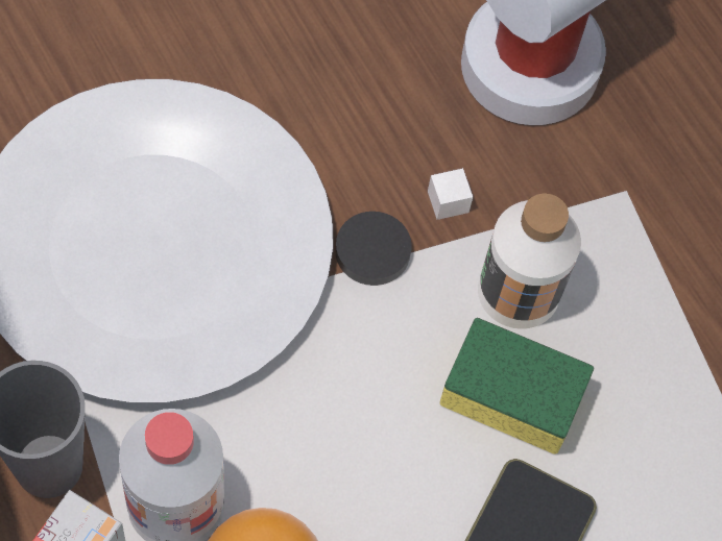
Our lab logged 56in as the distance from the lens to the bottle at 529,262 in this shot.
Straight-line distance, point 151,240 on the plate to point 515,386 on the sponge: 13.6in.
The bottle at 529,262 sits 56in from the camera.
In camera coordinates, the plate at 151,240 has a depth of 60.2in.
